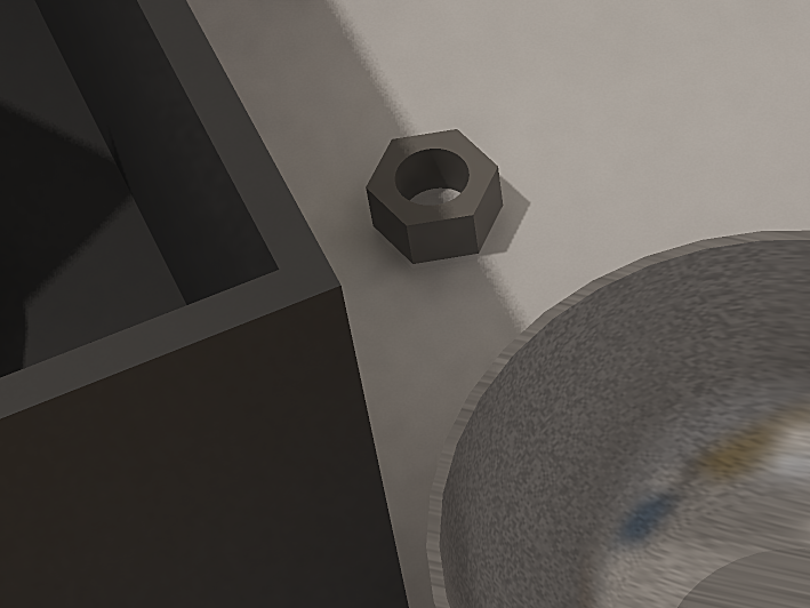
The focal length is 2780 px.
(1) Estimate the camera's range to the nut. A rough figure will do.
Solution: 78 cm
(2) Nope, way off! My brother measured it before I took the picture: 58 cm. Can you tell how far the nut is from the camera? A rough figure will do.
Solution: 58 cm
